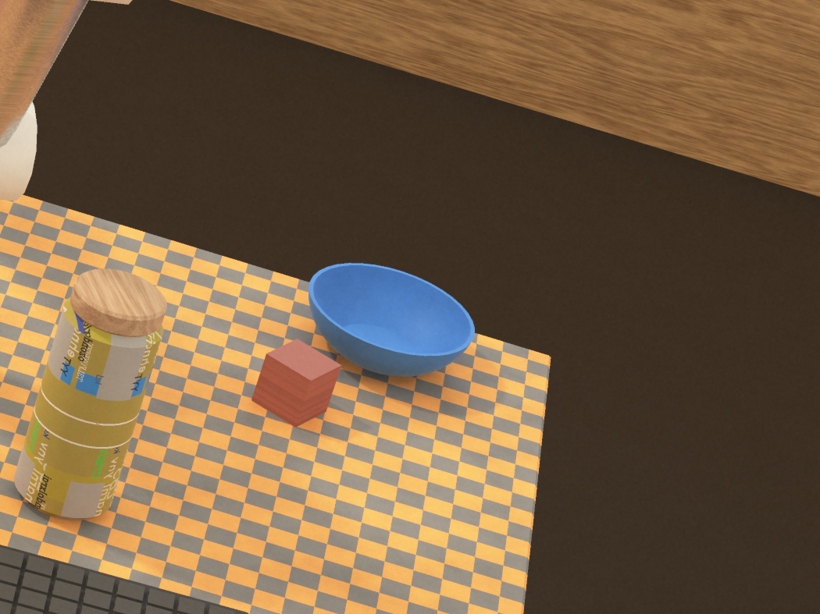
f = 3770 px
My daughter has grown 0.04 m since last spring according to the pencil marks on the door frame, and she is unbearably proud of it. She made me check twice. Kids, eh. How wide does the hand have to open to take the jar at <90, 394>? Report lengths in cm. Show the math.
Distance from the camera ≈ 232.7 cm
Edge pixels: (42, 380), (140, 409)
Size in pixels = √((140 − 42)² + (409 − 380)²) = 102 px
Physical size = distance from the camera × size in pixels ÷ focal length = 232.7 × 102 ÷ 3770 = 6.3 cm
